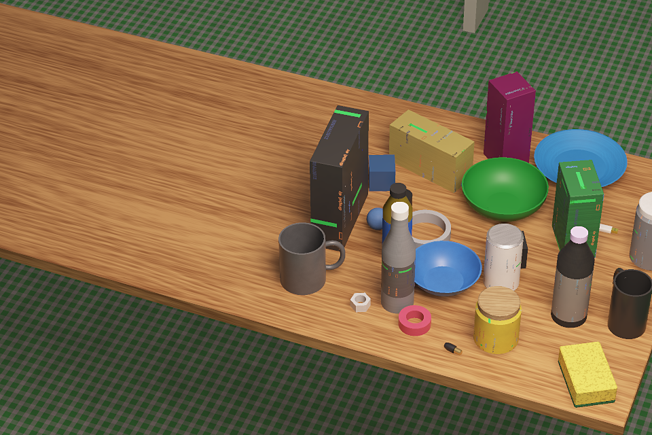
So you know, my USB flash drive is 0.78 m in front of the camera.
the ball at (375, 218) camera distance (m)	3.15
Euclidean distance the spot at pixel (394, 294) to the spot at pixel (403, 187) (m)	0.2
